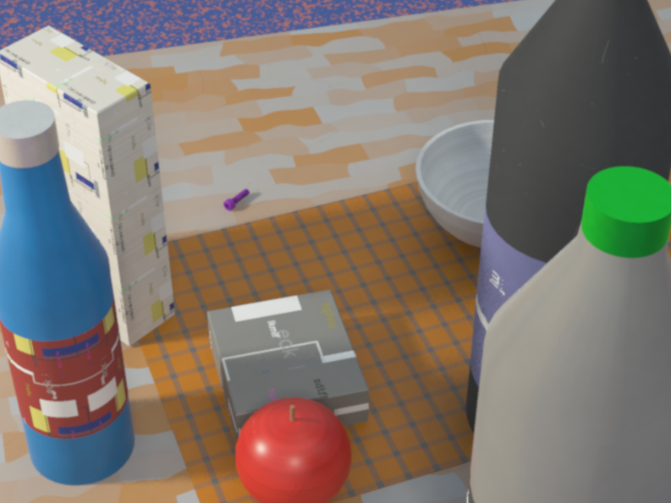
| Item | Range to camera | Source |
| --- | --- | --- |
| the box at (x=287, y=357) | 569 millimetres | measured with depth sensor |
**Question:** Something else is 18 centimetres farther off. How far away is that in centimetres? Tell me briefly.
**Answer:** That would be 74.9 centimetres.

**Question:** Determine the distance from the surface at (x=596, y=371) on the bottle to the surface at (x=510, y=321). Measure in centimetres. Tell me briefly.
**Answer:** I get 3 centimetres.

